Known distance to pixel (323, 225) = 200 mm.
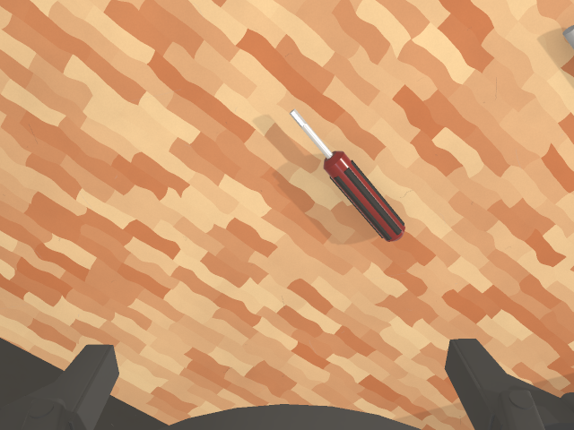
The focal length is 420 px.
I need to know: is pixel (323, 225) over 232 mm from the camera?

no

